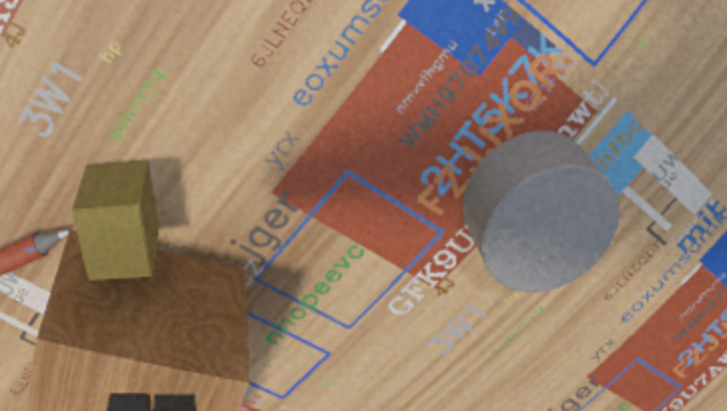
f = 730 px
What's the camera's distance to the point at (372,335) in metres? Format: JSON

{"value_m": 0.268}

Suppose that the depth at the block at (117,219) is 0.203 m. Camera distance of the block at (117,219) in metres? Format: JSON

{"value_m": 0.203}

